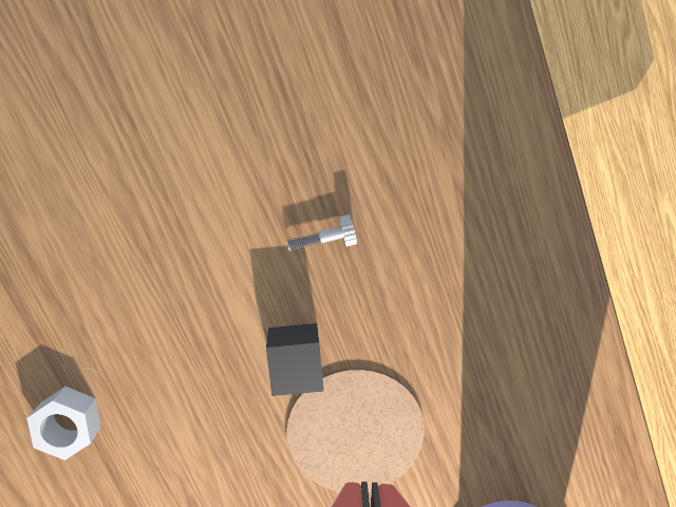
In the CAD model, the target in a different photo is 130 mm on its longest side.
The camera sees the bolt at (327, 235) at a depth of 332 mm.
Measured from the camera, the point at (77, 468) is 372 mm away.
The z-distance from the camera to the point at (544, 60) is 331 mm.
